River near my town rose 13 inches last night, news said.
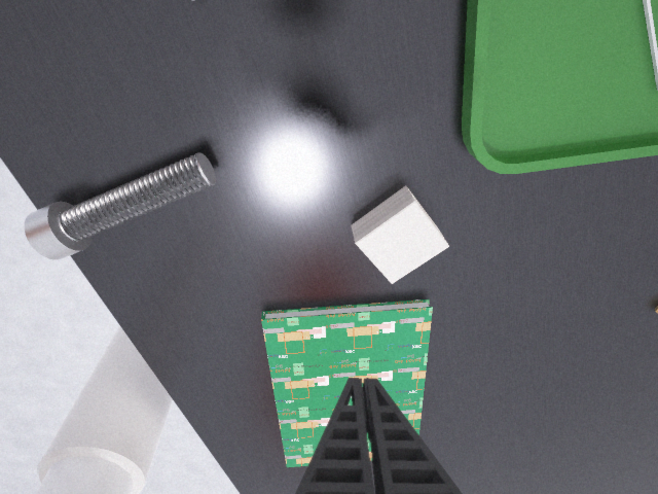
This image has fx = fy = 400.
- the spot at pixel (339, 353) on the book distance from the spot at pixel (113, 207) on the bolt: 7.3 inches
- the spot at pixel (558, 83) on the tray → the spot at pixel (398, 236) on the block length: 4.8 inches
